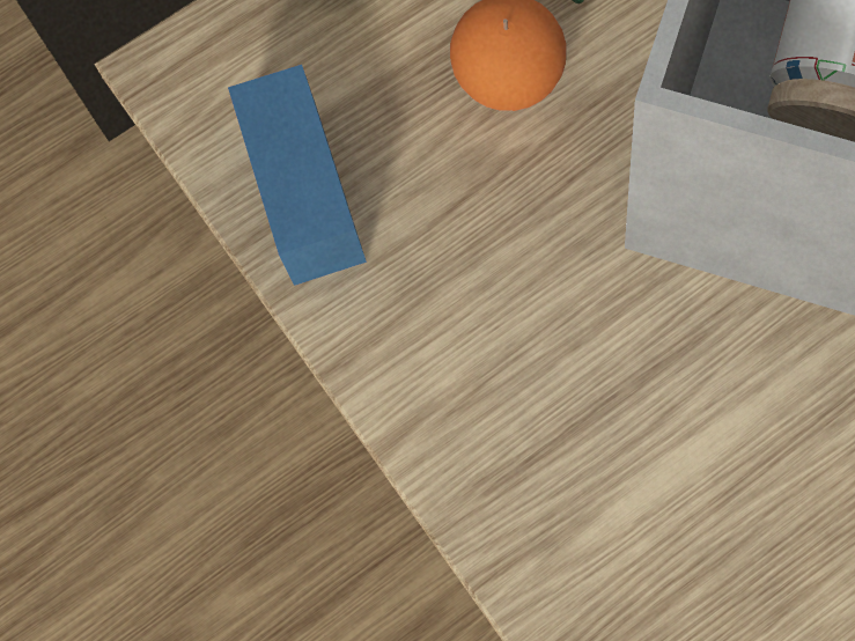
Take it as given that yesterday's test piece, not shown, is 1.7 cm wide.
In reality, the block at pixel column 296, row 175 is 4.6 cm wide.
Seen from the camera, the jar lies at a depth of 91.8 cm.
